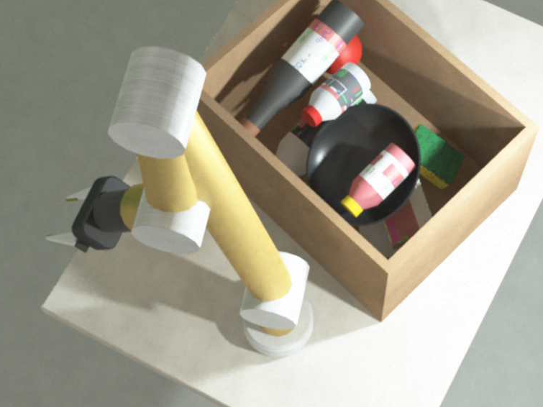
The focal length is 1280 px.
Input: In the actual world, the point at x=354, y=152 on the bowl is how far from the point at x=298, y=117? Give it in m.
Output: About 0.17m.
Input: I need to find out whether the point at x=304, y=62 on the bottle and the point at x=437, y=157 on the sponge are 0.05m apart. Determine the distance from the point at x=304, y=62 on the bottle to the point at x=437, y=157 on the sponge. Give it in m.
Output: About 0.26m.
